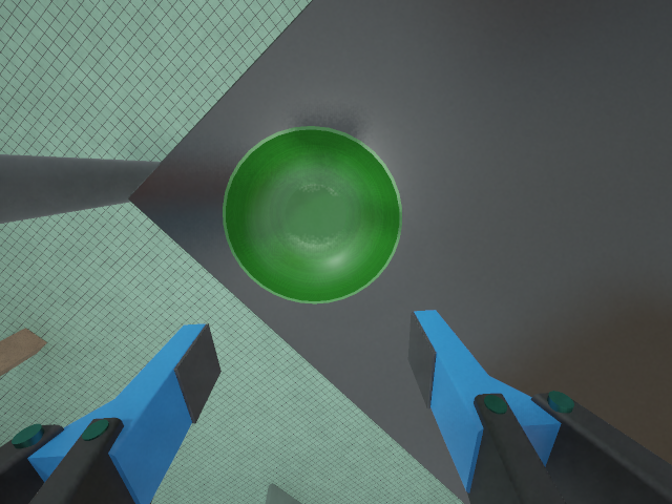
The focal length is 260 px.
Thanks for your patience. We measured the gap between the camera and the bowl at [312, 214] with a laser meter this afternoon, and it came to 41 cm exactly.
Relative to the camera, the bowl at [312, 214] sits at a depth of 41 cm.
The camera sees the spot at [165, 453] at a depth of 9.2 cm.
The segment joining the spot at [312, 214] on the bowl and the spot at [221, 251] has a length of 16.5 cm.
